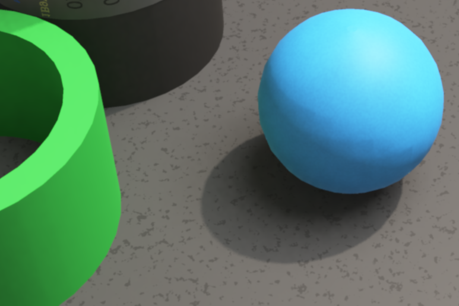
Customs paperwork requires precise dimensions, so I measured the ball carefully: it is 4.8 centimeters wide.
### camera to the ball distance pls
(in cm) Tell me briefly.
The camera is separated from the ball by 24.1 centimeters.

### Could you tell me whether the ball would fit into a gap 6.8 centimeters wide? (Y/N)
Y

